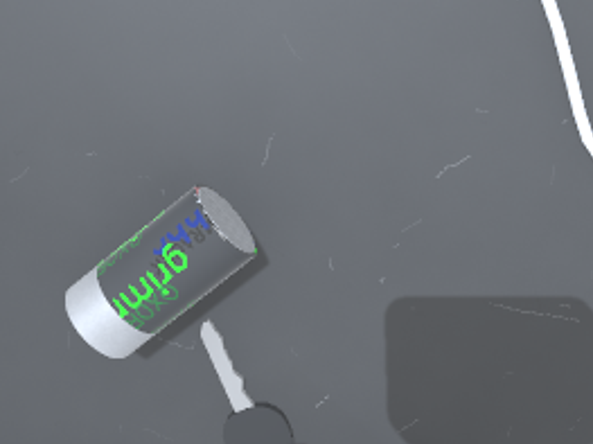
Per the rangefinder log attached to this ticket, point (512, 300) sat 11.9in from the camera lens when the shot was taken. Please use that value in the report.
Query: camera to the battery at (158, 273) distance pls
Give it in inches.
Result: 10.8
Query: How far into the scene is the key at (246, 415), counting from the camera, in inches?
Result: 12.5
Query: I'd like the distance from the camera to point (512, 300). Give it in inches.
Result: 11.9
